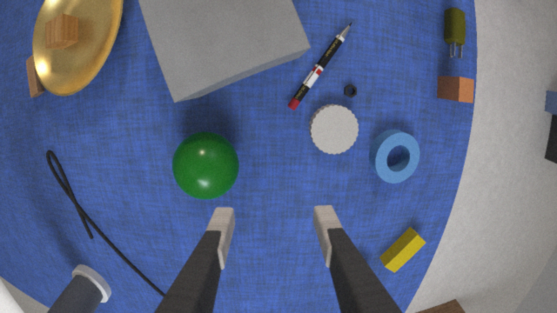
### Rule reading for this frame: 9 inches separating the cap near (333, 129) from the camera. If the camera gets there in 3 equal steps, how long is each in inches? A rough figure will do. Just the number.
3

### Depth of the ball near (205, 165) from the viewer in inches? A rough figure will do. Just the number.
7

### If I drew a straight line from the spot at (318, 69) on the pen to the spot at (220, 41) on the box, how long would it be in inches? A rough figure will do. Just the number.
4

